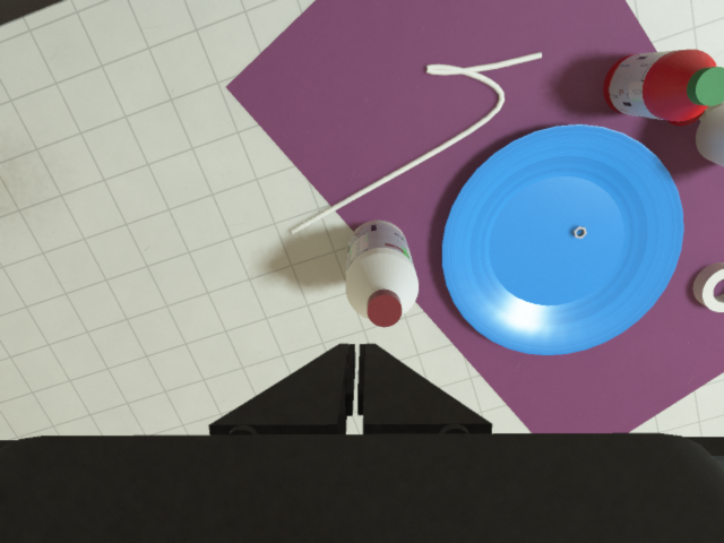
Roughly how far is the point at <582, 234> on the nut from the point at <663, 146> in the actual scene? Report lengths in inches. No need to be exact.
5
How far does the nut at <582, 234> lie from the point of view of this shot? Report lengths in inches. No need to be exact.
24
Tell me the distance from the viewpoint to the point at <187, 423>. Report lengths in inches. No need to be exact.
28
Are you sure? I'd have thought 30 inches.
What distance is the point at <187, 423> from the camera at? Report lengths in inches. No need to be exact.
28
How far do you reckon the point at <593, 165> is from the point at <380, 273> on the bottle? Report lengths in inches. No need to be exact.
11
